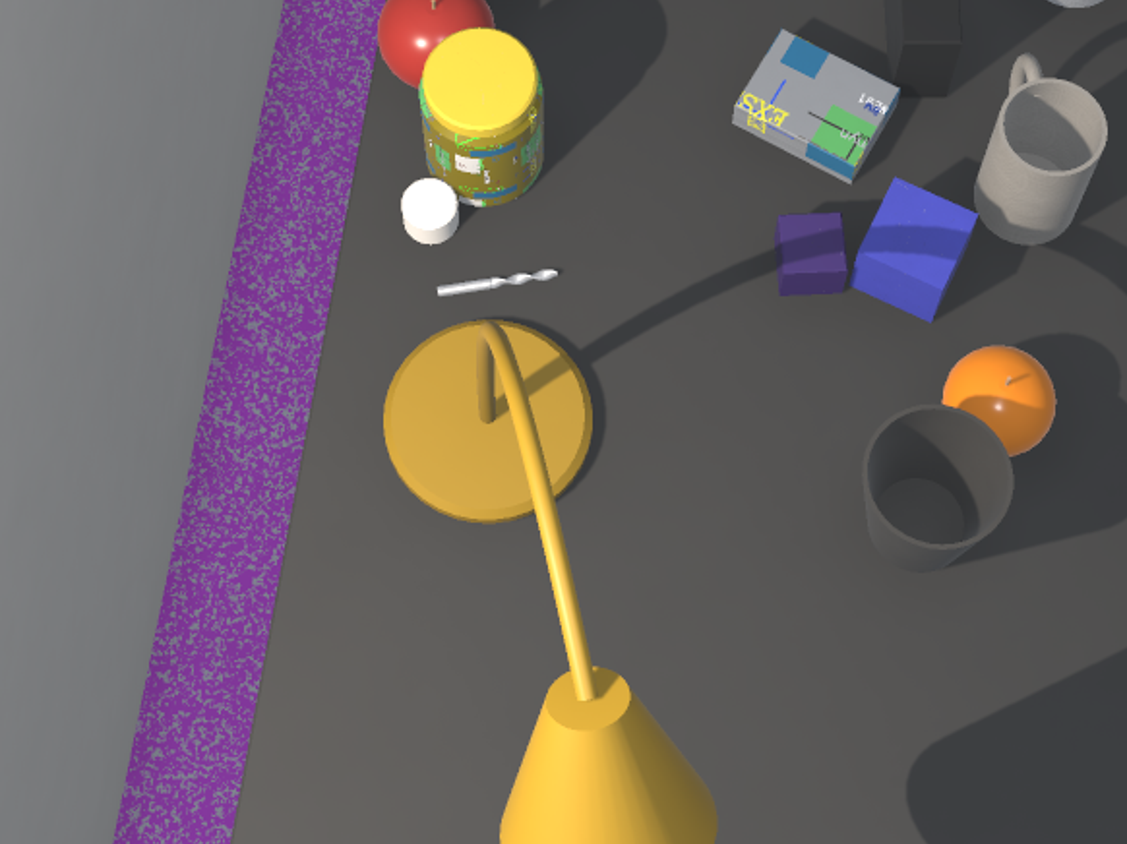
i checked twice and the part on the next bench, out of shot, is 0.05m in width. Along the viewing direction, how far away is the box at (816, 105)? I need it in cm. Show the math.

True size ≈ 9.0 cm
Endpoints: (754, 75), (877, 136)
Size in pixels = √((877 − 754)² + (136 − 75)²) = 137 px
Focal length ≈ 2650 px
Depth = focal length × true size ÷ size in pixels = 2650 × 9.0 ÷ 137 = 174.1 cm
